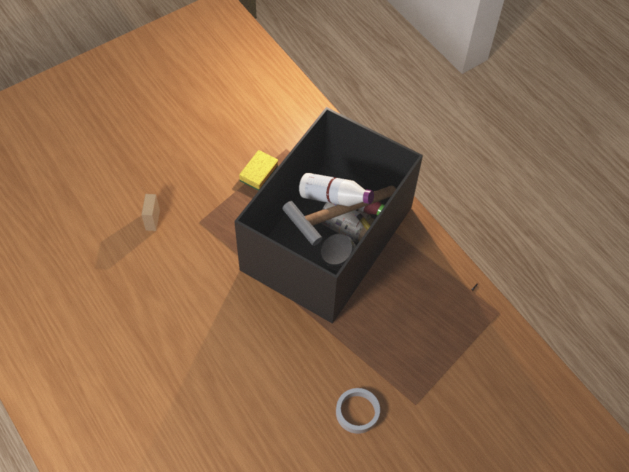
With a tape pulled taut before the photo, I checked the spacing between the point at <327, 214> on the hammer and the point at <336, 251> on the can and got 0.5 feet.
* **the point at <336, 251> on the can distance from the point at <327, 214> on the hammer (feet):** 0.5
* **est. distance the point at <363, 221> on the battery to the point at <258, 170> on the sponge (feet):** 1.1
